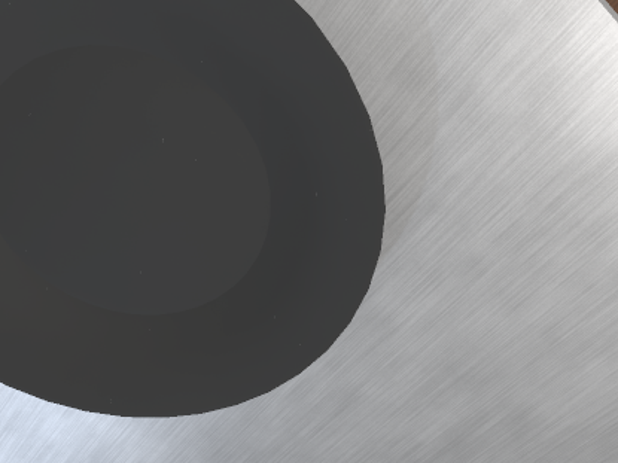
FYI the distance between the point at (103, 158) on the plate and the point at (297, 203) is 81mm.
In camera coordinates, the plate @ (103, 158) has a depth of 224mm.
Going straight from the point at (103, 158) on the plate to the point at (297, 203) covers 81mm.
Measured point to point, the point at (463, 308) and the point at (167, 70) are 172mm apart.
